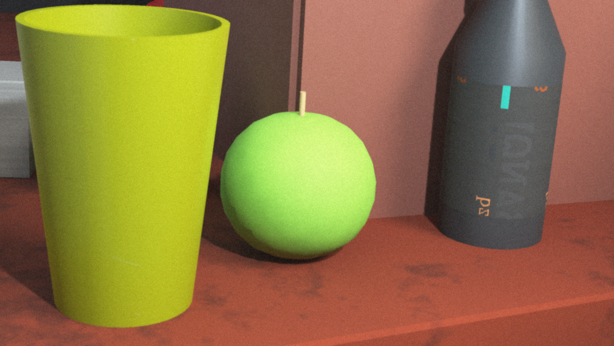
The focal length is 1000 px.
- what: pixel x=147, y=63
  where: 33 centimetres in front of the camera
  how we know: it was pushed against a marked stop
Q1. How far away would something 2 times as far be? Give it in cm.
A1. 66 centimetres

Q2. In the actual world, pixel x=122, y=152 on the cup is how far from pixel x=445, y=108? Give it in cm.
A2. 20.4 centimetres

